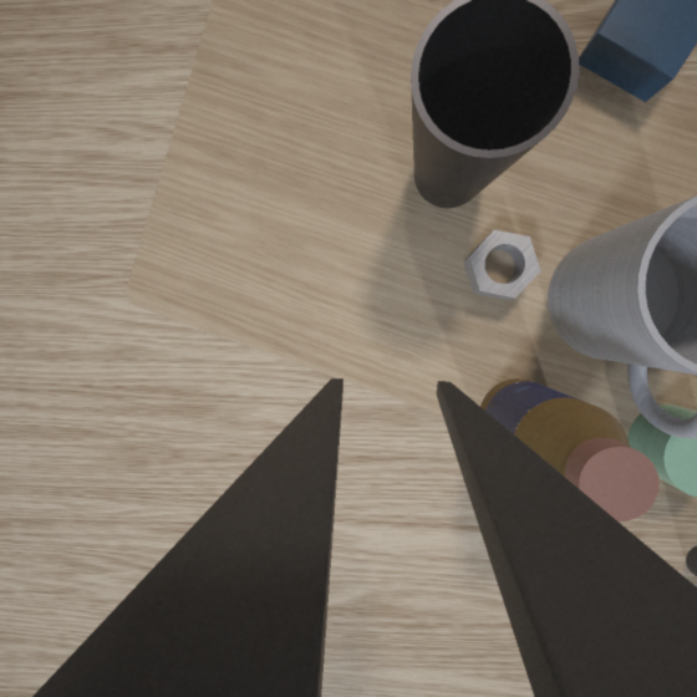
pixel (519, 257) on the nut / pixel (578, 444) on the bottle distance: 5.3 inches
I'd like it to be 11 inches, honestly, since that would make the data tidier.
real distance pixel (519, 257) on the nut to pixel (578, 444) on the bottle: 5.3 inches
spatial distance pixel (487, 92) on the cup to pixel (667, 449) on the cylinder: 8.9 inches
